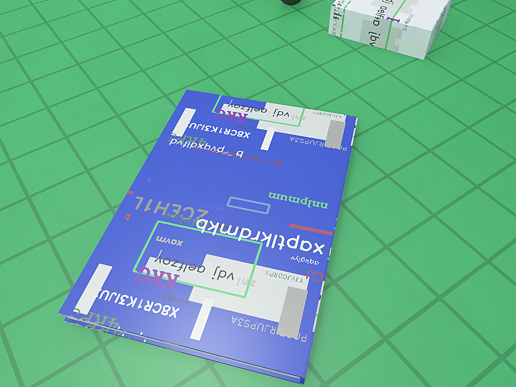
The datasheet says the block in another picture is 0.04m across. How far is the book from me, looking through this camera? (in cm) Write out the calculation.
True span ≈ 12.8 cm
Edge pixels: (119, 207), (331, 251)
Span in pixels = √((331 − 119)² + (251 − 207)²) = 217 px
Focal length ≈ 480 px
Depth = focal length × true span / span in pixels = 480 × 12.8 / 217 = 28.3 cm
